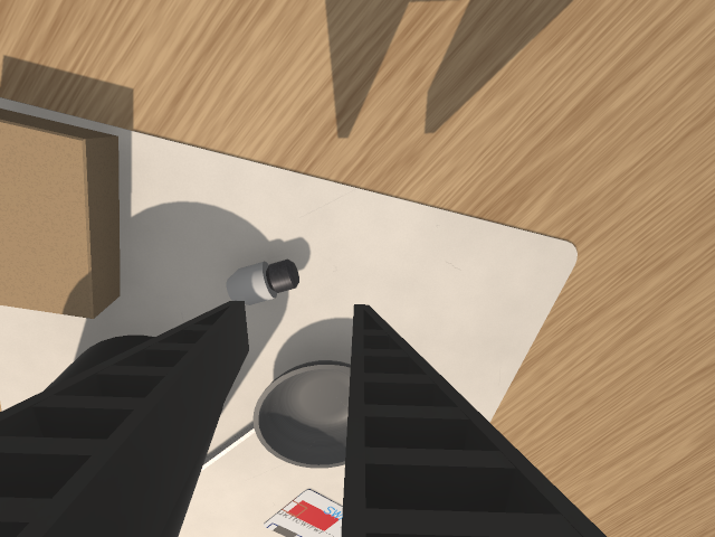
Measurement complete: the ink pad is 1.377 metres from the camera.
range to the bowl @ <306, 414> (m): 0.223
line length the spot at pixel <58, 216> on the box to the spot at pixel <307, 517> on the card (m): 0.264
